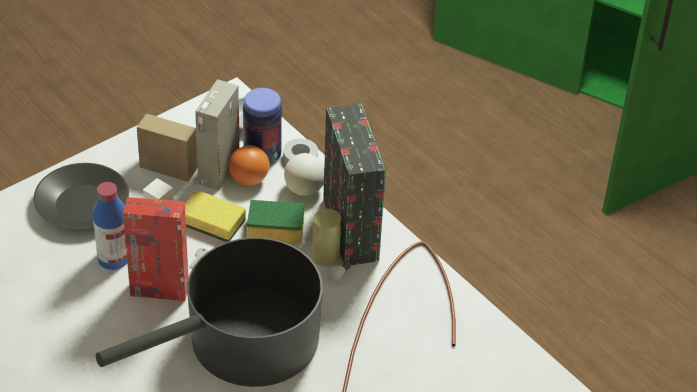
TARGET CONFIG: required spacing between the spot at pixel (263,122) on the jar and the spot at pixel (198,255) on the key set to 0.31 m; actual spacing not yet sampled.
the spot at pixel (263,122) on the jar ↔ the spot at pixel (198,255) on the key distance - 0.25 m.
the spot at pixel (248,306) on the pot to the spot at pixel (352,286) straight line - 0.17 m.
